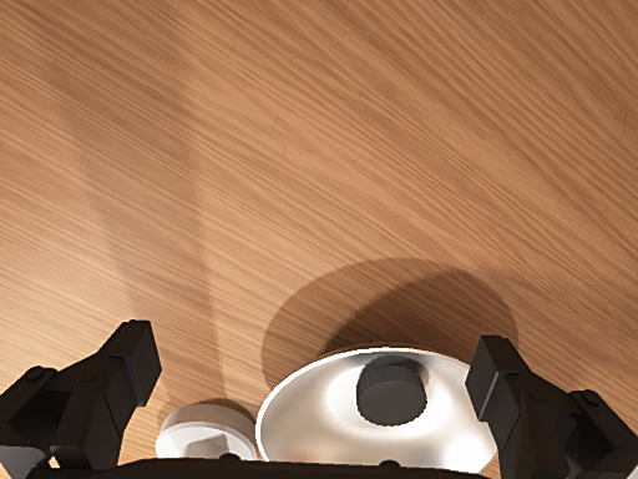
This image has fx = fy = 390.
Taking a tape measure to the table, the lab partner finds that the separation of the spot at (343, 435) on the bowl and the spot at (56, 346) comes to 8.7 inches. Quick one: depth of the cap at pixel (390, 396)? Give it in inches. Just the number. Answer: 10.6
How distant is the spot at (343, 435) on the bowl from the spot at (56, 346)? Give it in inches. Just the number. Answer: 8.7
